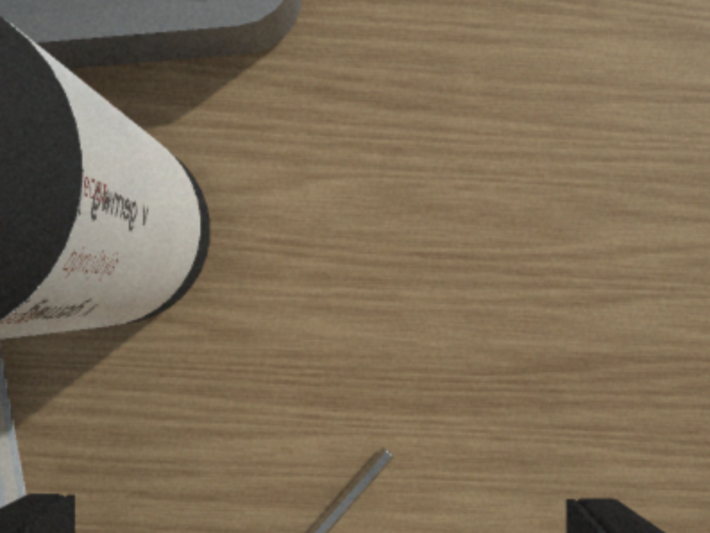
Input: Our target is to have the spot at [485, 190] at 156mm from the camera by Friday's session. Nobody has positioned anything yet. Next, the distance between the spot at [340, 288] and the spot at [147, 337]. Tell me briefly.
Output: 62mm or so.
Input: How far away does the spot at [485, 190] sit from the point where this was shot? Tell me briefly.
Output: Close to 216mm.
